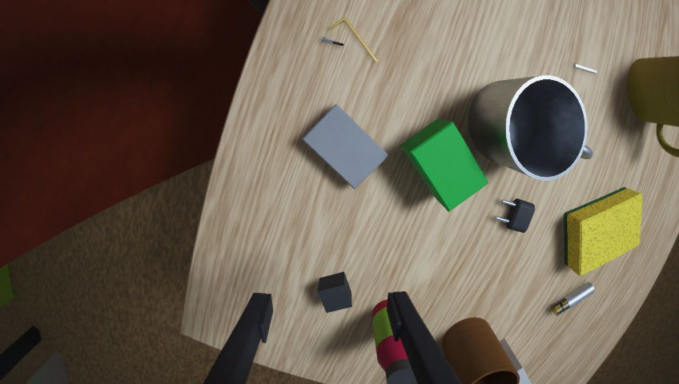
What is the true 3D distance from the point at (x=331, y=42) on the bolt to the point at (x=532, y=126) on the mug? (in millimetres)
221 mm
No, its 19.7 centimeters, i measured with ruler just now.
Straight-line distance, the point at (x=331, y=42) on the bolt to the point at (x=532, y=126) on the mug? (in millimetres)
197 mm
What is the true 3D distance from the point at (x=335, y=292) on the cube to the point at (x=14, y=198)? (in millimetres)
418 mm
